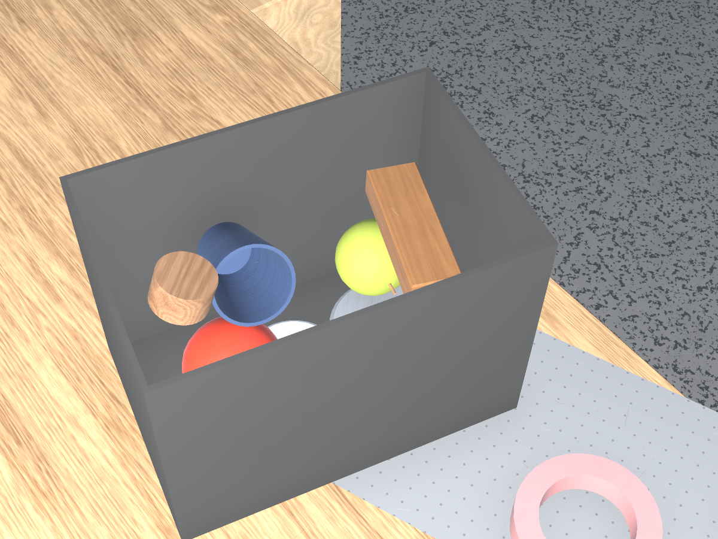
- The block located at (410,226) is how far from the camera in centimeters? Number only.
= 82.8
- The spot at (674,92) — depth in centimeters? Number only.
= 219
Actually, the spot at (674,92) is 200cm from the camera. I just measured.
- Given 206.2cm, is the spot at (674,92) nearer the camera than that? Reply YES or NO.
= YES
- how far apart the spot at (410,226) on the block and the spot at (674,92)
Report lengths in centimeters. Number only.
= 139
